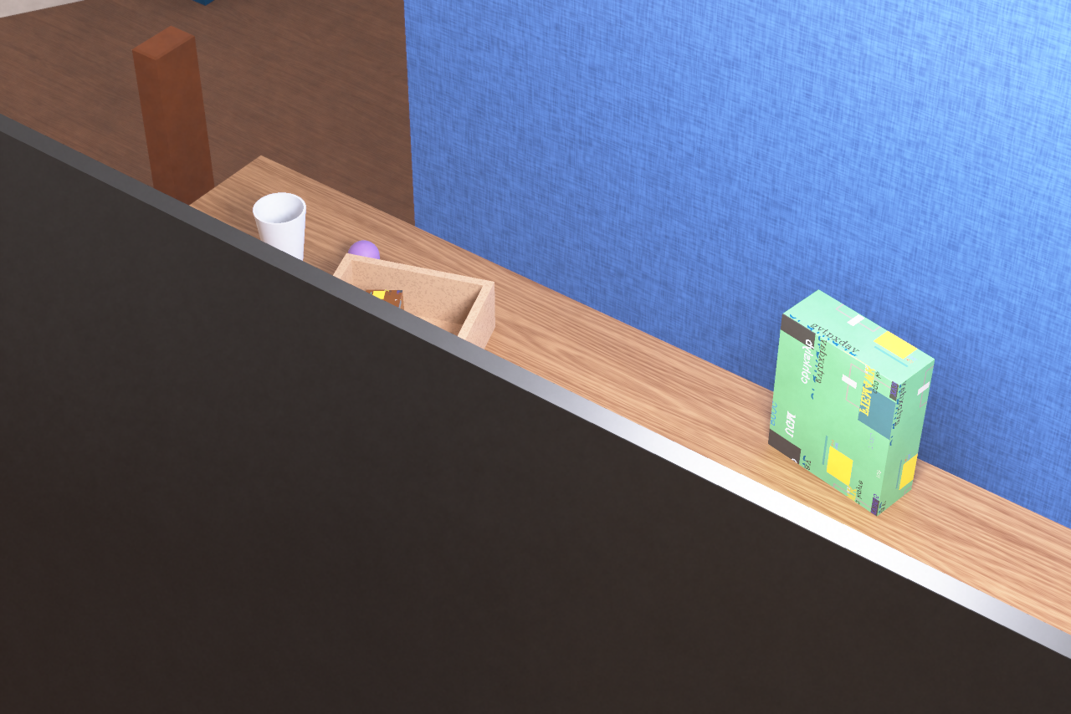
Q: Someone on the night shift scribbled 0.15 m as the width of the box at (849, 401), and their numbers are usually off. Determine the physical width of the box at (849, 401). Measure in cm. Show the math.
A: Depth ~ 225.8 cm
Edge pixels: (777, 361), (919, 445)
Span in the image = sqrt((919 - 777)**2 + (445 - 361)**2) = 165 px
Focal length ~ 1960 px
True span = depth * span in the image / focal length = 225.8 * 165 / 1960 = 19.0 cm
